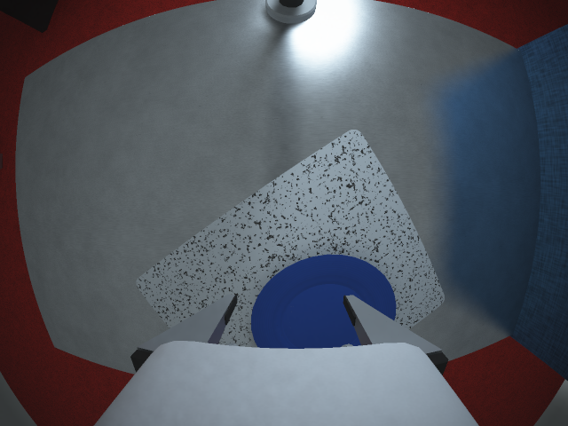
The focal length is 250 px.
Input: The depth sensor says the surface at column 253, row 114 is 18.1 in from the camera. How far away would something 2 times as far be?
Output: That comes to 36.2 in.
